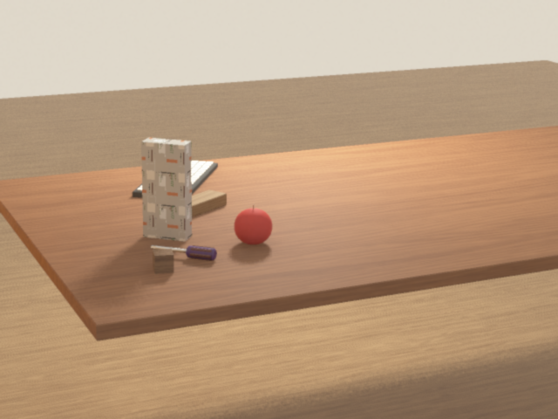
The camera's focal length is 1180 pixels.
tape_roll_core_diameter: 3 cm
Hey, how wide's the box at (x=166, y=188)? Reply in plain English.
Somewhere near 10 cm.
